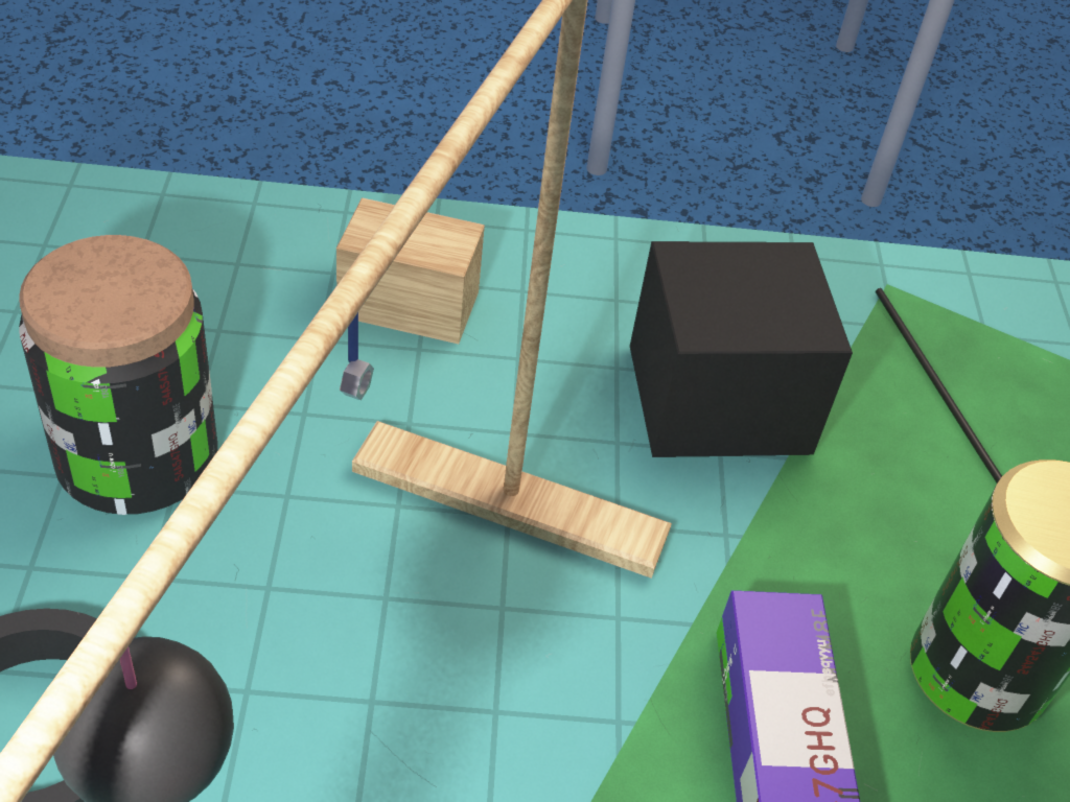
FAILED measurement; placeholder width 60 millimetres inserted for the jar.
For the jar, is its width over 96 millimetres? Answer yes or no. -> no
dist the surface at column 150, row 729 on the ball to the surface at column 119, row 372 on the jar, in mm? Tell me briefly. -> 322 millimetres or so.
